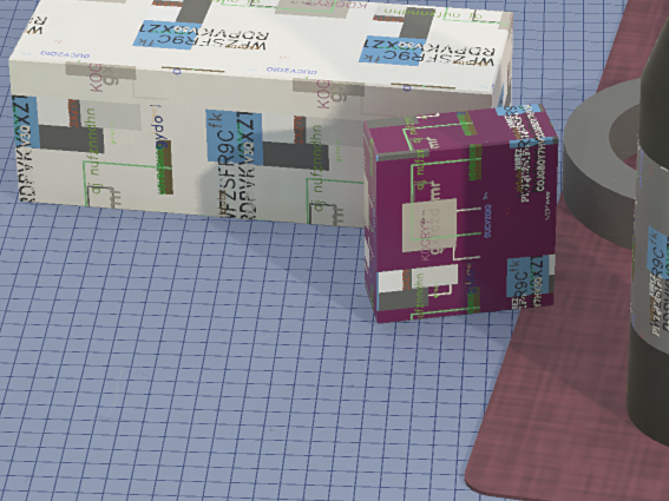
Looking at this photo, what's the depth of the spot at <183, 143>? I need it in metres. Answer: around 1.264 m
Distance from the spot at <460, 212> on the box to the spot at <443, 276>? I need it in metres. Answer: around 0.029 m
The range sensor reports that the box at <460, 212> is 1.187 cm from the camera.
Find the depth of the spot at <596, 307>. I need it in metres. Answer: around 1.217 m
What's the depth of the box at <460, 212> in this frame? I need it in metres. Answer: It looks closer to 1.187 m, so I'd double-check that 1.187 cm.
